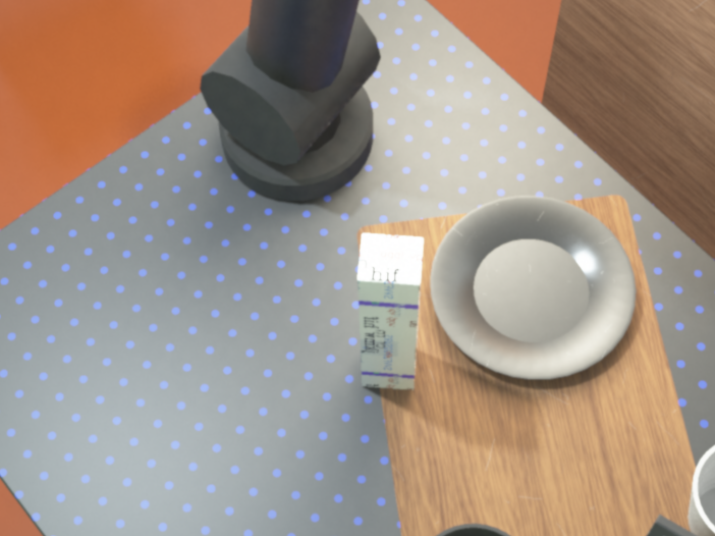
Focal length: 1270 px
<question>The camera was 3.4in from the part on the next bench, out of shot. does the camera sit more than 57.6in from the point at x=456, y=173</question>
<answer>No.</answer>
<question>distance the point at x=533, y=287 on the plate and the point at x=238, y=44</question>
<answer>Roughly 12.9in.</answer>
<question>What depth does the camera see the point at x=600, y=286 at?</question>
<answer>Roughly 43.6in.</answer>
